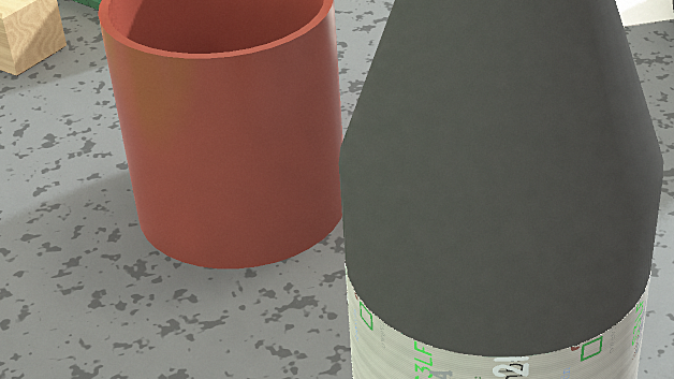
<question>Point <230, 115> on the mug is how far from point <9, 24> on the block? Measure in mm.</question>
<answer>177mm</answer>
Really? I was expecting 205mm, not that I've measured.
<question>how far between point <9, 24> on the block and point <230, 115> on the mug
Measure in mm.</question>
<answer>177mm</answer>
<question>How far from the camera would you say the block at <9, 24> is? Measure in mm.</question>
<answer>512mm</answer>
